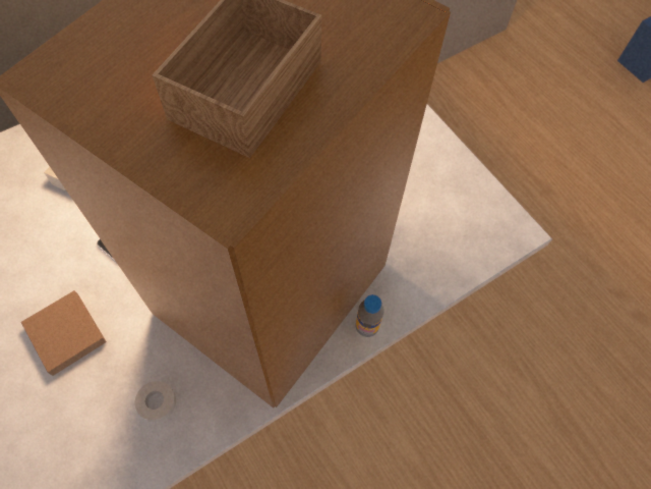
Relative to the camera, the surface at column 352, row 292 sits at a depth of 102.2 cm.
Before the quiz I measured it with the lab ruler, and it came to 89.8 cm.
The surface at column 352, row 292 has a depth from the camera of 89.8 cm.
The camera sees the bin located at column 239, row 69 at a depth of 49.1 cm.
